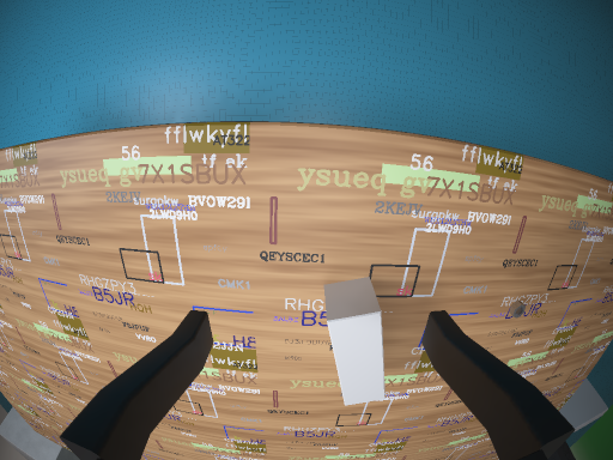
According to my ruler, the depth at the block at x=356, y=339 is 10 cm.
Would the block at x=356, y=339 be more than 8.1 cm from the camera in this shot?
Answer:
yep
